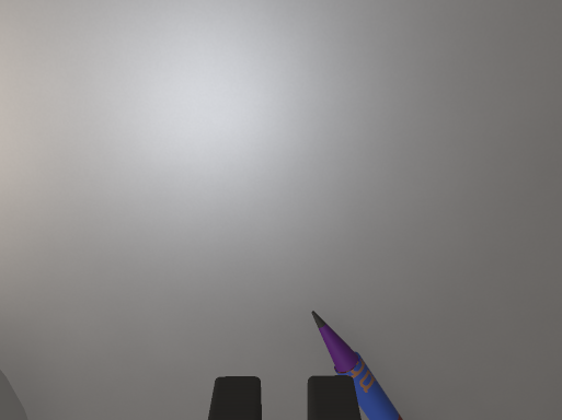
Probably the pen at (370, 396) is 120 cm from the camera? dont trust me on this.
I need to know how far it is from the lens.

Its depth is about 17.2 cm.

